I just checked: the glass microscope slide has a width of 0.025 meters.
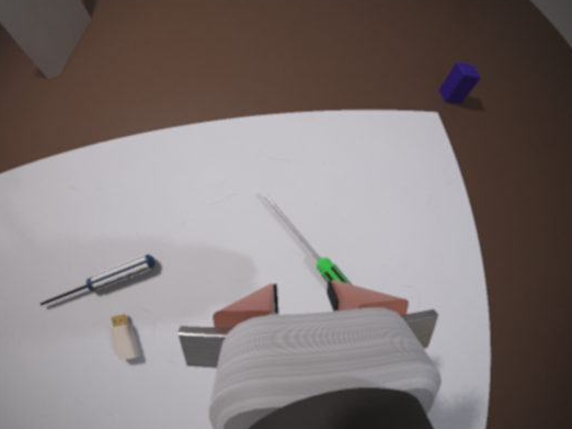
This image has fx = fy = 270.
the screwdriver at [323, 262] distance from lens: 0.196 meters.
